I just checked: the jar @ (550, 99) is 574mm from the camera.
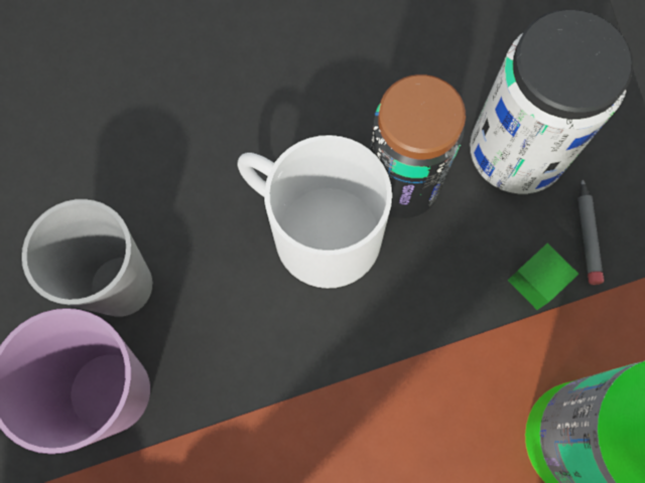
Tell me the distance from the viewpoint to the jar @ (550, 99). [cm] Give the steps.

Depth: about 57.4 cm (as stated)
No estimate is needed, so the answer is 57.4 cm.
